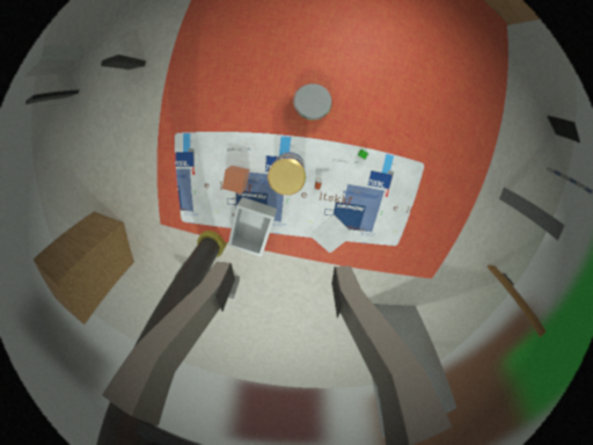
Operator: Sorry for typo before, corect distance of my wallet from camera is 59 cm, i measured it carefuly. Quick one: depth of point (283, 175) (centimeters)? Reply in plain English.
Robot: About 36.5 cm from the camera.
